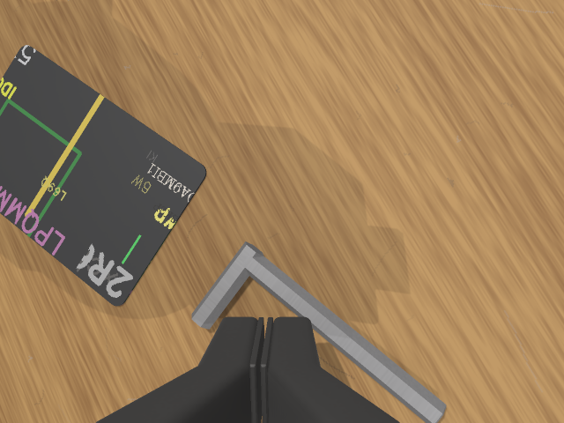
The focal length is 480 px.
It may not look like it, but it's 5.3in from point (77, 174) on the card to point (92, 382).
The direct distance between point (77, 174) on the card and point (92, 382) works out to 5.3in.
